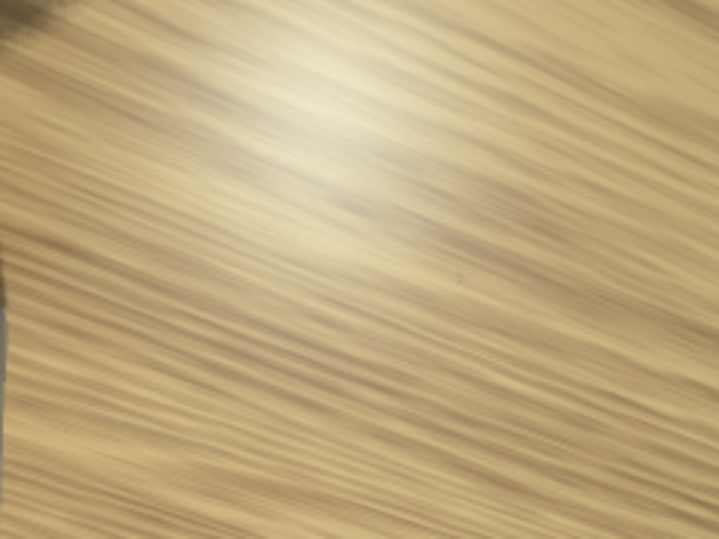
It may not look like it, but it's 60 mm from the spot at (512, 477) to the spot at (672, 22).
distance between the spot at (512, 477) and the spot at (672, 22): 60 mm.
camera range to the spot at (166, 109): 81 mm.
